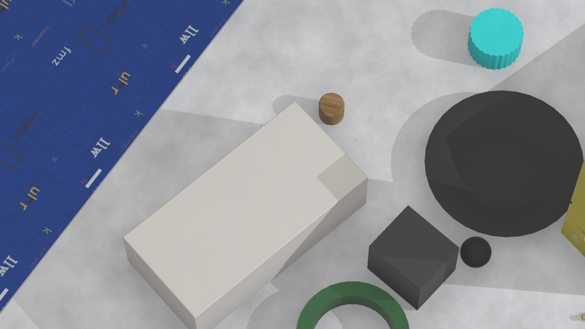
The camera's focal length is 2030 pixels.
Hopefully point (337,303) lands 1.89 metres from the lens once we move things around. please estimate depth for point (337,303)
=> approximately 1.88 metres
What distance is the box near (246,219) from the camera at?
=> approximately 1.85 metres
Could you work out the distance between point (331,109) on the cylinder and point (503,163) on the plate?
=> approximately 0.17 metres
